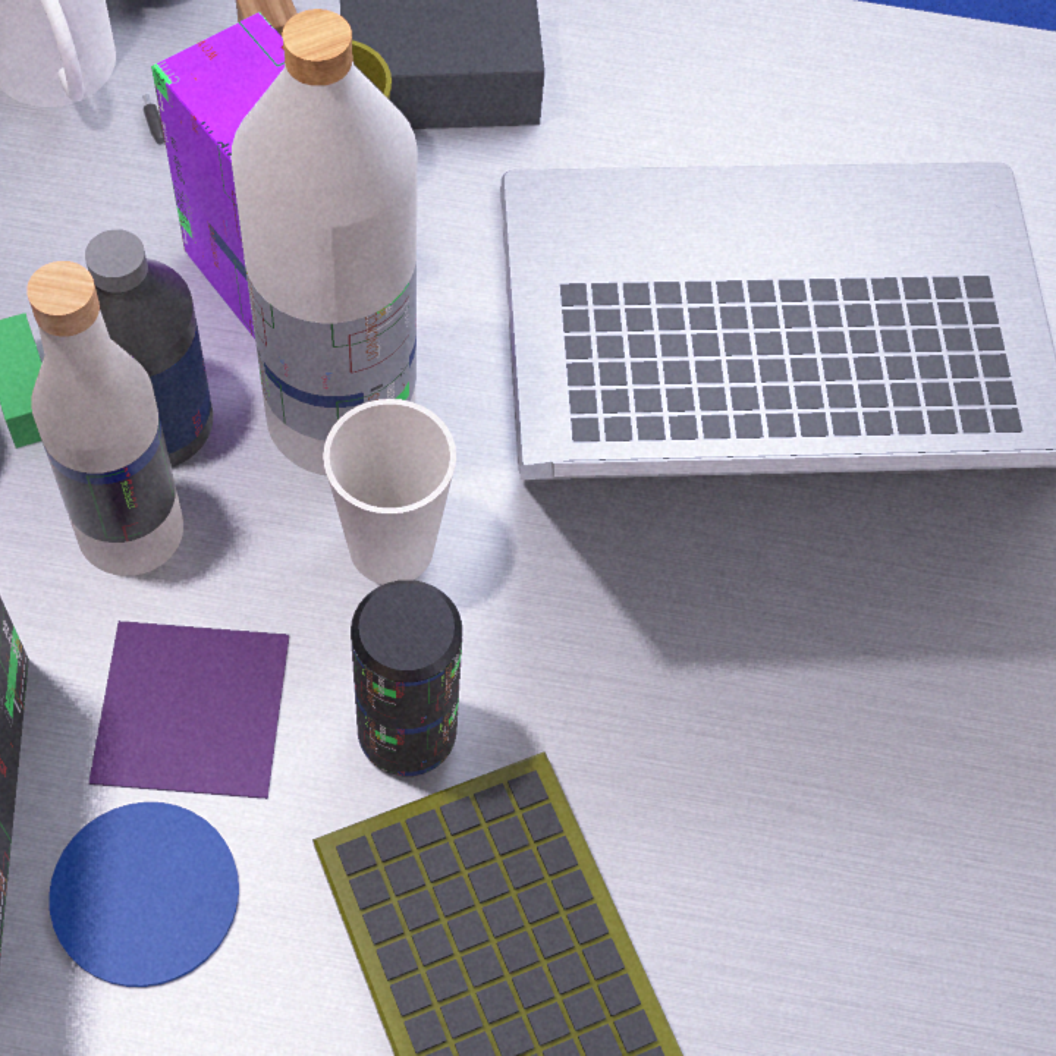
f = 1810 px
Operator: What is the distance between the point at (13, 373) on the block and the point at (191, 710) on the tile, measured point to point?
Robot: 8.9 in
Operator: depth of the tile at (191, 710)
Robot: 38.1 in
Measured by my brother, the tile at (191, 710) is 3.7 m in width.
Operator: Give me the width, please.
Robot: Roughly 3.7 in. The 3.7 m figure must have the wrong number or unit.
